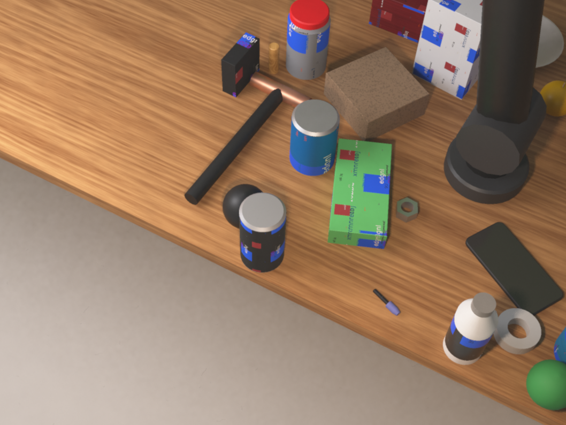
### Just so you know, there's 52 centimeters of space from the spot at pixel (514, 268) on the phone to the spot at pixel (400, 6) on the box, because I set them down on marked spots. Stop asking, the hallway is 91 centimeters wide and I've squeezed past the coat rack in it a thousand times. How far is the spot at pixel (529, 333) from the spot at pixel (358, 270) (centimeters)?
Roughly 26 centimeters.

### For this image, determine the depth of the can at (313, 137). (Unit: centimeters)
Roughly 123 centimeters.

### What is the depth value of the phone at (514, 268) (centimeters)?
Roughly 122 centimeters.

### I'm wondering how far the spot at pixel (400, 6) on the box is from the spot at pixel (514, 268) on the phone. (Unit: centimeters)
52 centimeters.

